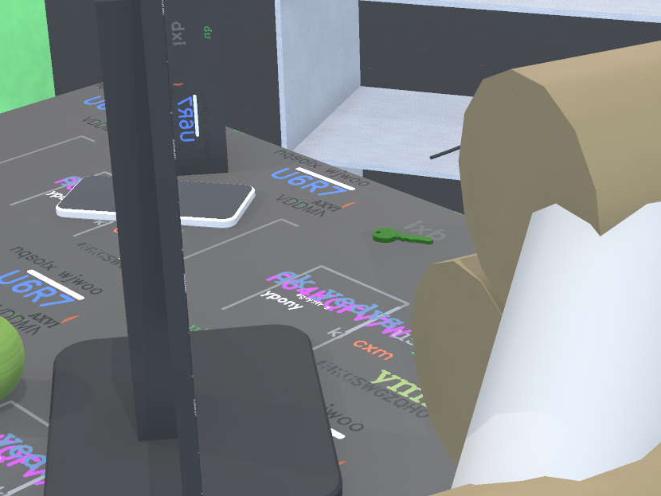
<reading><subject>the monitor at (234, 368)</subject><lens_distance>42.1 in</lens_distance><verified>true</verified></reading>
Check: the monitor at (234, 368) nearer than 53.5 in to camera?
Yes.
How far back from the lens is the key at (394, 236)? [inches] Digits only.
49.9
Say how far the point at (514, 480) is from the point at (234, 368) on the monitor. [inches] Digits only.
20.7
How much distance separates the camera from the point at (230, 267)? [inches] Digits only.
48.6
